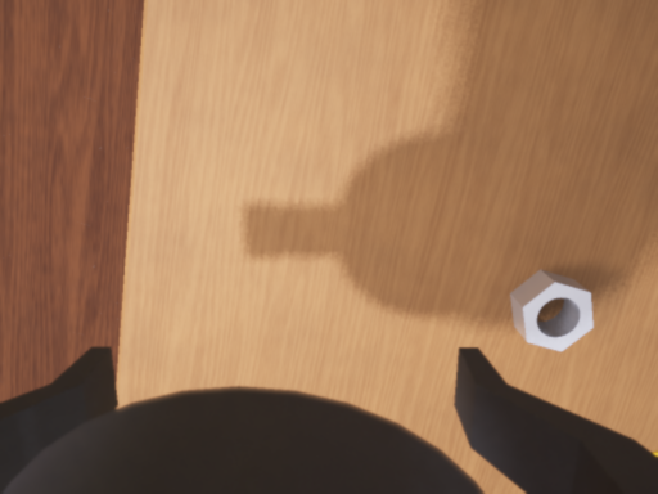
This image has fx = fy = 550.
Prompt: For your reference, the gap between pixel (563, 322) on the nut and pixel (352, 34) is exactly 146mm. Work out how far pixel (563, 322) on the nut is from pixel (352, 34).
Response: 146mm

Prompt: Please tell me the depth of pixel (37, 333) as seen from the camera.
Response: 814mm

